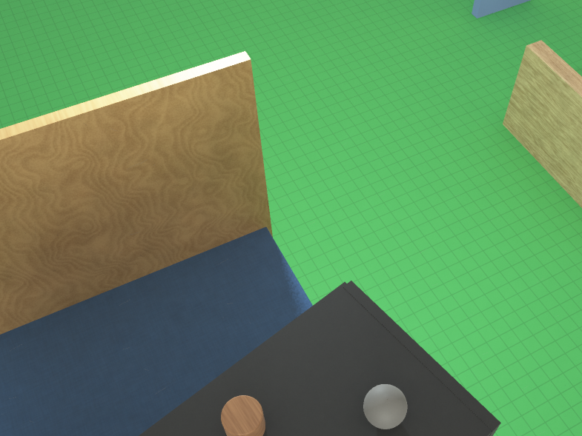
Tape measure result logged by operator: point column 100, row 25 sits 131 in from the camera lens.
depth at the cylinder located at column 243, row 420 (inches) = 24
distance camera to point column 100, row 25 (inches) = 131
